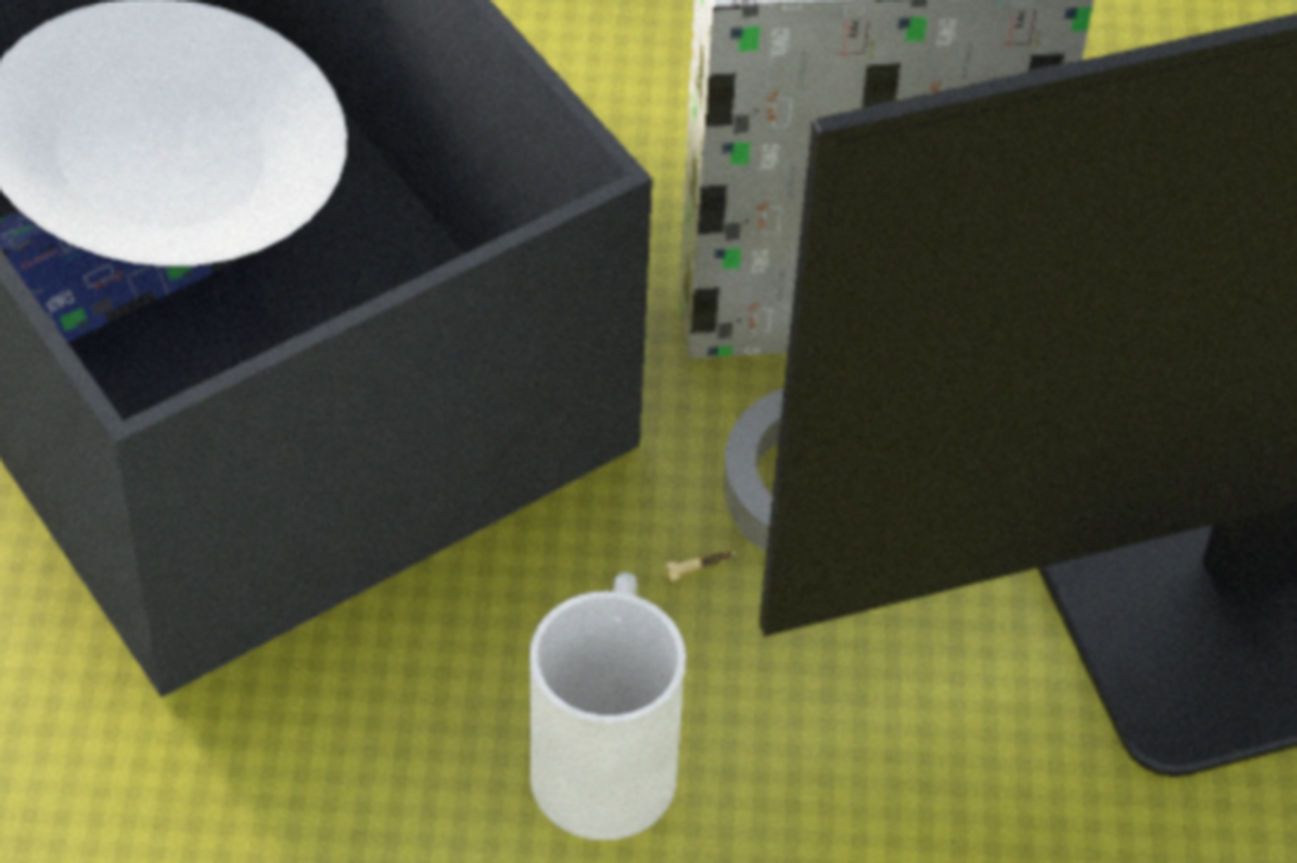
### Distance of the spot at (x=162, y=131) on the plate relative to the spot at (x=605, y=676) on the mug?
0.39 m

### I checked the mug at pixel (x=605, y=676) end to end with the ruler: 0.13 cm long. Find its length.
Roughly 0.13 m. The 0.13 cm figure must have the wrong number or unit.

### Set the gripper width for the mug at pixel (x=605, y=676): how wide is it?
0.07 m

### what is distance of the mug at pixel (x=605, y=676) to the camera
1.54 m

